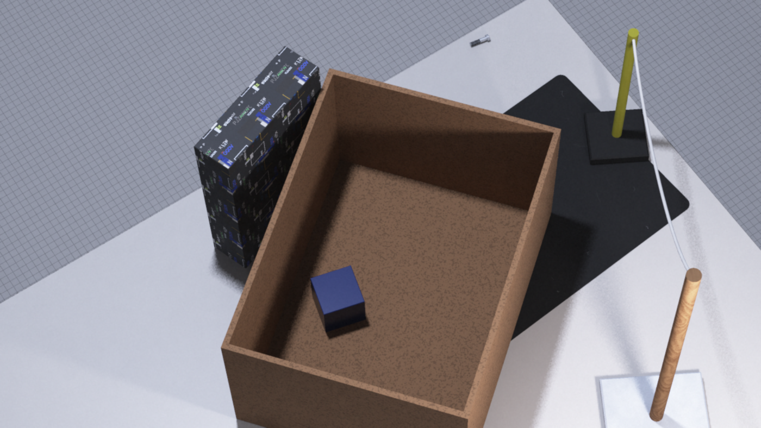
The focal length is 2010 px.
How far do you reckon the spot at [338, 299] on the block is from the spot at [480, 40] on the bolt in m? 0.46 meters.
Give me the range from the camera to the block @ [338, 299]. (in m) 2.55 meters.
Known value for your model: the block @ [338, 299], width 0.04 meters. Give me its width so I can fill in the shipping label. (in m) 0.04 meters.
